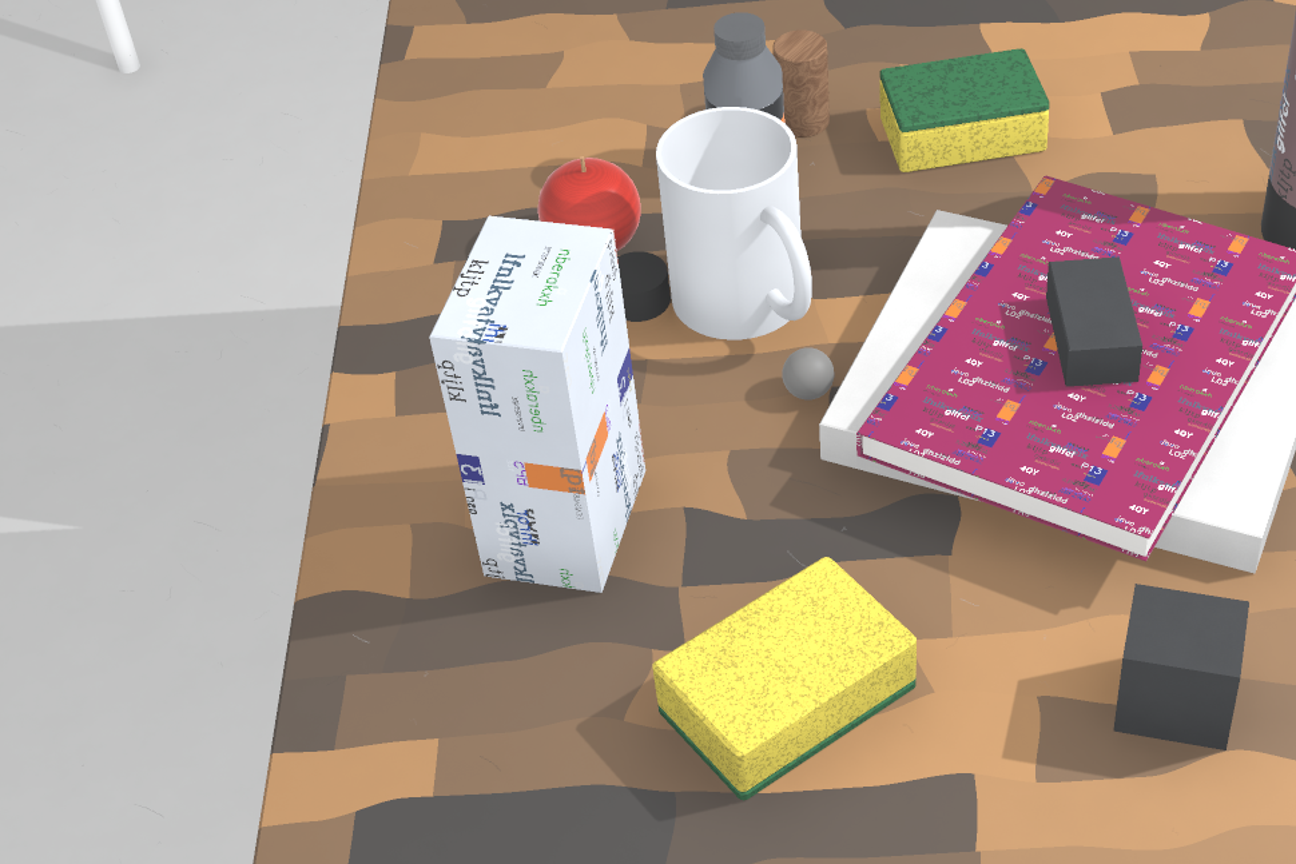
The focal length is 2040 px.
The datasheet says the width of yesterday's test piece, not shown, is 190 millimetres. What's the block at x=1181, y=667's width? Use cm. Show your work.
Depth ≈ 92.6 cm
Edges: (1123, 657), (1240, 676)
Apparent span = √((1240 − 1123)² + (676 − 657)²) = 119 px
True span = depth × apparent span / focal length = 92.6 × 119 / 2040 = 5.4 cm
